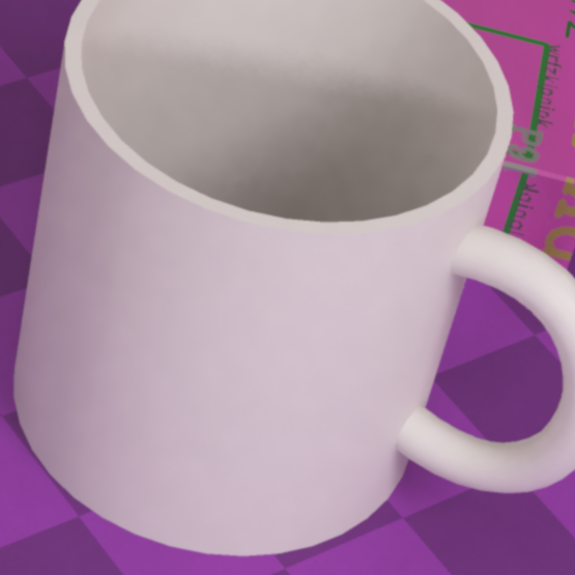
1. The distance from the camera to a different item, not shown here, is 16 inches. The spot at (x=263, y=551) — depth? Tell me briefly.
It's roughly 20.3 inches from the lens.
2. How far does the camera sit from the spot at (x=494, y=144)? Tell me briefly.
The spot at (x=494, y=144) sits about 18.9 inches away.
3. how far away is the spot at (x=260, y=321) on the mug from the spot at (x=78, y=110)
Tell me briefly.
2 inches or so.
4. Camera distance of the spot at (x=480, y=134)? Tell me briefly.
Maybe 19.7 inches.
